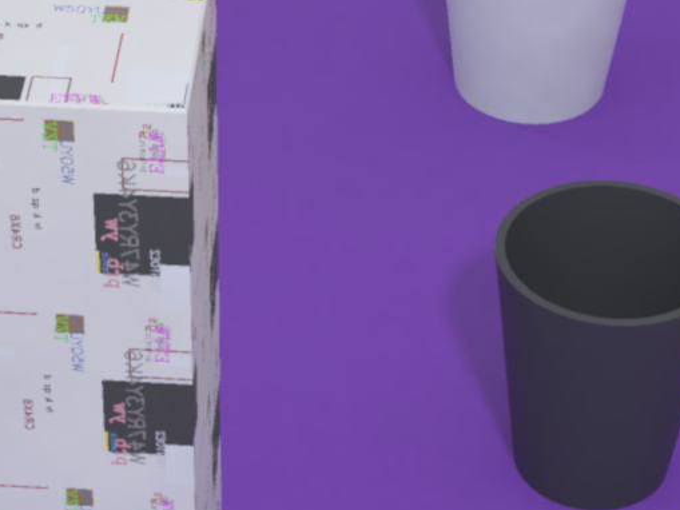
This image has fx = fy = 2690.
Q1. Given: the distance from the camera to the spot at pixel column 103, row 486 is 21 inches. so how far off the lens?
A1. The range from the camera to the spot at pixel column 103, row 486 is 21 inches.

